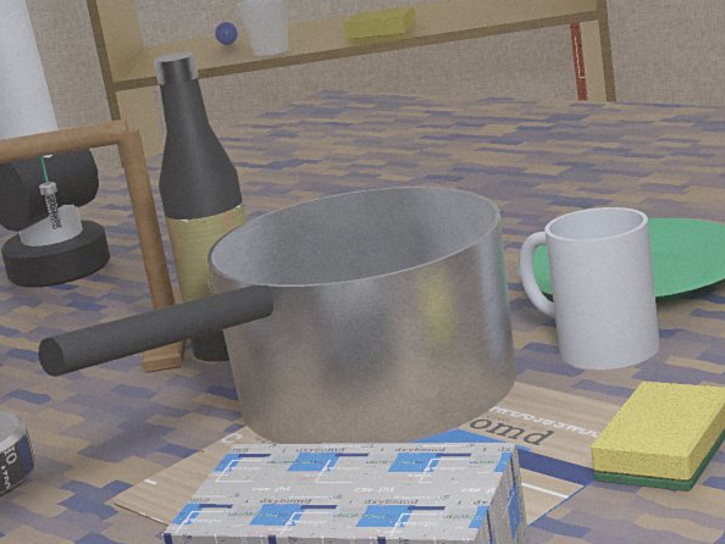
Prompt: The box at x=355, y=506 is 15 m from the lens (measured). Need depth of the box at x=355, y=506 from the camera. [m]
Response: 15 m can't be right. It looks like about 0.767 m.

